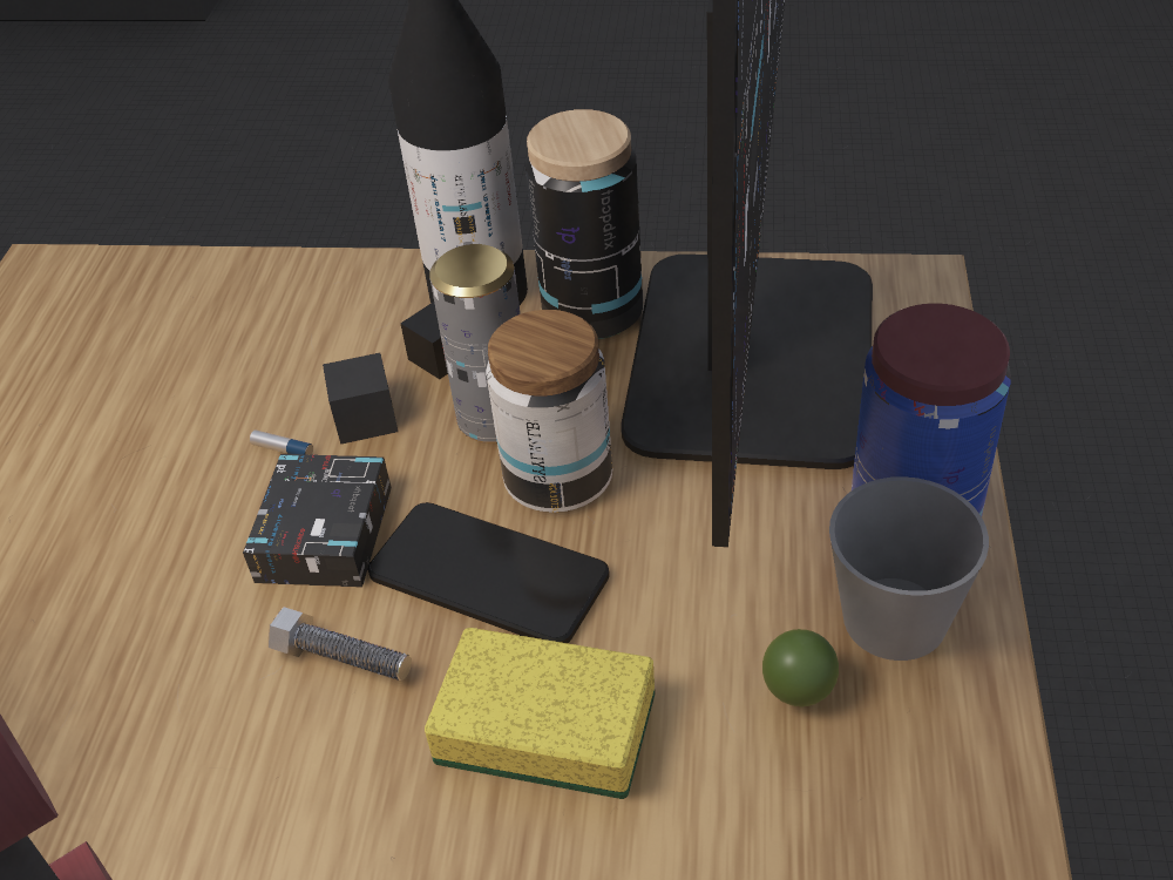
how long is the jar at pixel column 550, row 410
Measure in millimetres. I'd say 129 mm.
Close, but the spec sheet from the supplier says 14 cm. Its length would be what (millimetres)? No need to estimate: it's 140 mm.
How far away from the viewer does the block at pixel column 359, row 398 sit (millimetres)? The camera is 960 mm from the block at pixel column 359, row 398.
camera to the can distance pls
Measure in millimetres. That's 895 mm.
